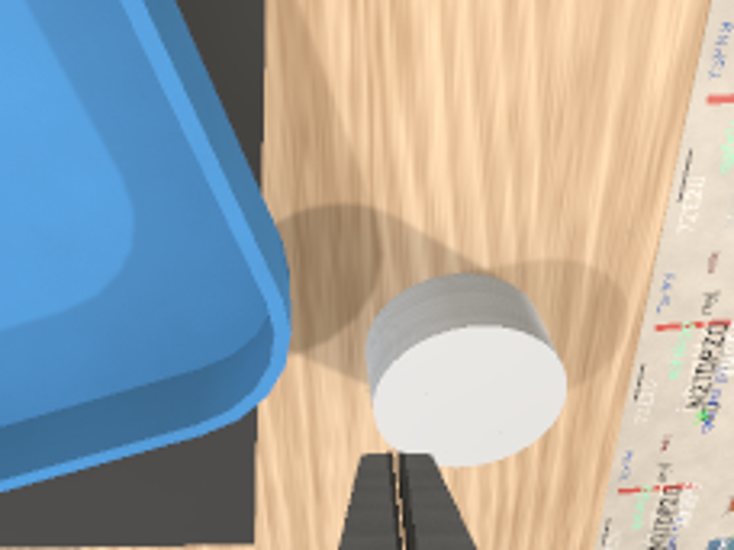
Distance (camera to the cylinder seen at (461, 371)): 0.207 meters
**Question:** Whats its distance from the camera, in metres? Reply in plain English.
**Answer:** 0.207 m, going by the figure you gave.

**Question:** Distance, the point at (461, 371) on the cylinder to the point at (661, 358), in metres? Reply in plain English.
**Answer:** It comes to 1.109 m.

